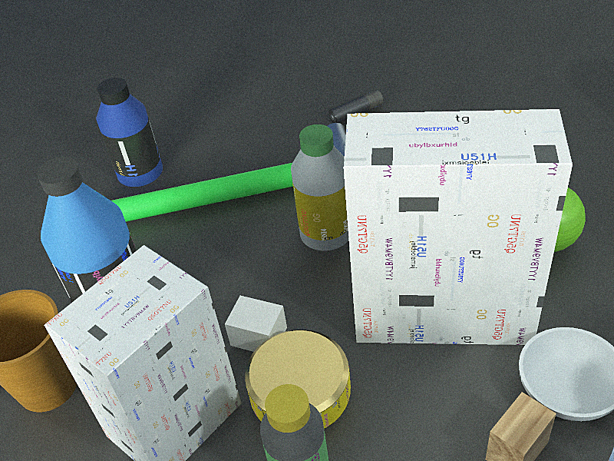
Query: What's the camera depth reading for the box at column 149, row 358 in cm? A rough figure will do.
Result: Approximately 51 centimeters.
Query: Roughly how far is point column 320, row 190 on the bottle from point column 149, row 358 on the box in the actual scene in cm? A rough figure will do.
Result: Approximately 25 centimeters.
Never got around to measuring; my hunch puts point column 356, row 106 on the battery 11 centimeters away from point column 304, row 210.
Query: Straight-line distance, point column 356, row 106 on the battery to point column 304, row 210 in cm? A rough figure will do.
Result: Approximately 21 centimeters.
